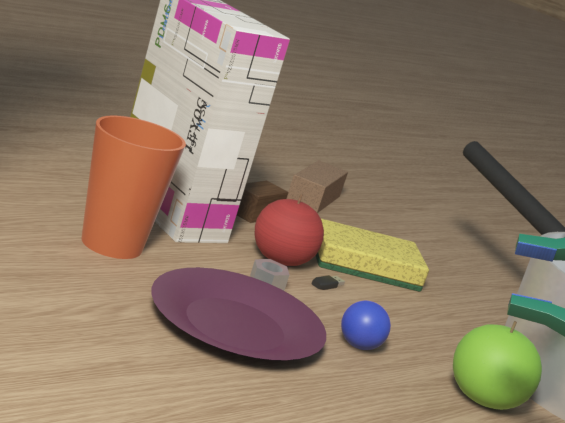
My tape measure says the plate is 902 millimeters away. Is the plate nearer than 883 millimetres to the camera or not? no
